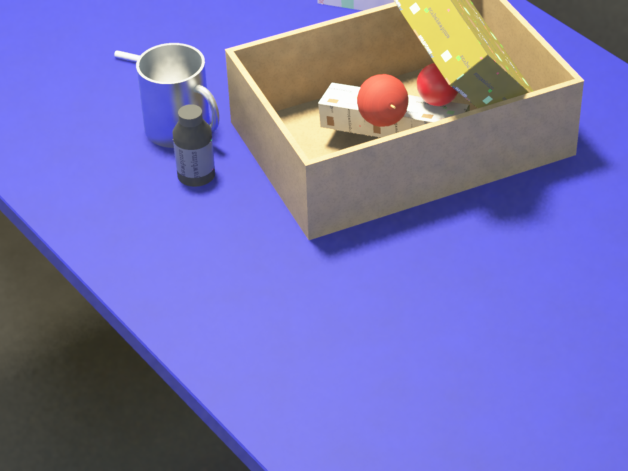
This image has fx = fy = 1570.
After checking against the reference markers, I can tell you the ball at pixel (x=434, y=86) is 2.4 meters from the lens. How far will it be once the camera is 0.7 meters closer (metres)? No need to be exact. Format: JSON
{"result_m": 1.7}

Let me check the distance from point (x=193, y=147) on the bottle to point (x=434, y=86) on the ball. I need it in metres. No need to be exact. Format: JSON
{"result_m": 0.4}

